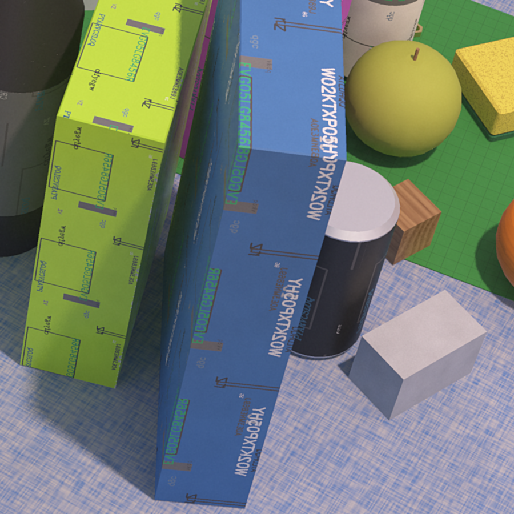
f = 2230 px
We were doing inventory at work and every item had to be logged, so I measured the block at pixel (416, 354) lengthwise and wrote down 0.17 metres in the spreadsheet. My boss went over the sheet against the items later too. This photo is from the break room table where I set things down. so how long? 0.17 metres.
